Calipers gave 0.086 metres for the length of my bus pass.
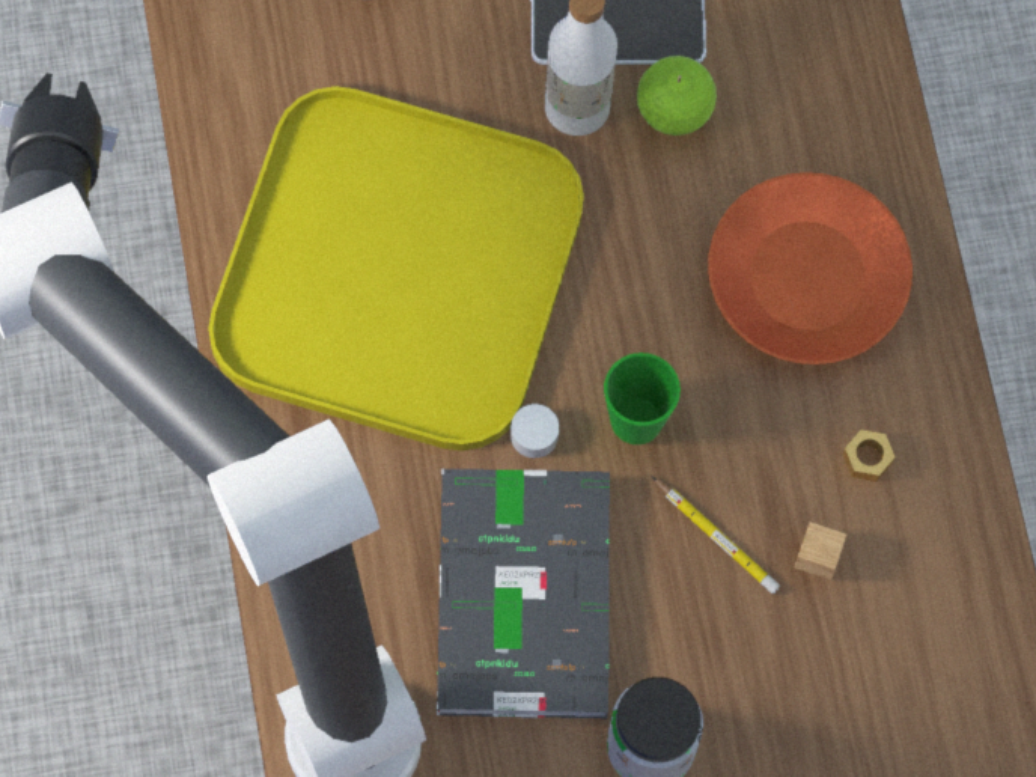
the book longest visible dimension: 0.22 metres
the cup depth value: 3 metres
